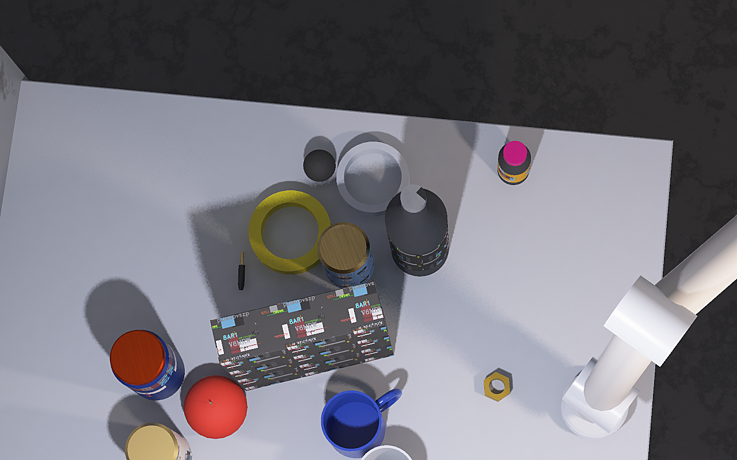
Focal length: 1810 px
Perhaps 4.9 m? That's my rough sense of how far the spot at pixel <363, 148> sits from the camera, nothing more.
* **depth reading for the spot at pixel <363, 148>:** 2.39 m
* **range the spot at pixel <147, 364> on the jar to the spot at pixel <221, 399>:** 0.12 m
